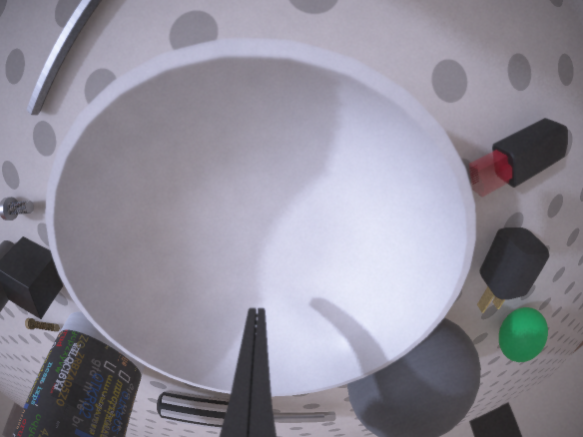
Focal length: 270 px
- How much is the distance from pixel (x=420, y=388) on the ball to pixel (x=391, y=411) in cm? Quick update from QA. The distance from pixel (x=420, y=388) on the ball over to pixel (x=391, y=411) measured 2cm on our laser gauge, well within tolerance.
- 2cm
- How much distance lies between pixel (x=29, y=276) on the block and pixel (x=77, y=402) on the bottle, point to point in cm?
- roughly 8.9cm
